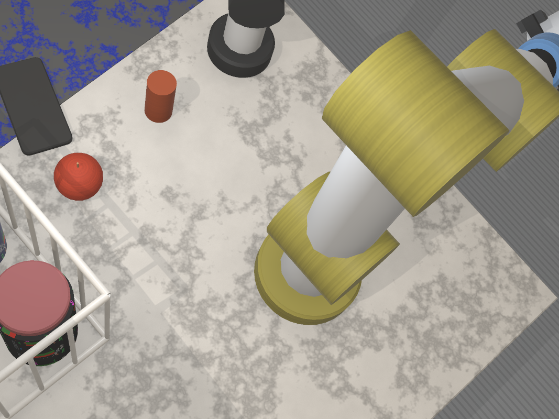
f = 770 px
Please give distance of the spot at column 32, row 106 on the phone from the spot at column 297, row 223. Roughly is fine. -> 17 inches
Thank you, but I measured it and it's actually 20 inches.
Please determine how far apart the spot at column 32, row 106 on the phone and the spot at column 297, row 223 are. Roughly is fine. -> 20 inches
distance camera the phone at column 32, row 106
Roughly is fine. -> 49 inches
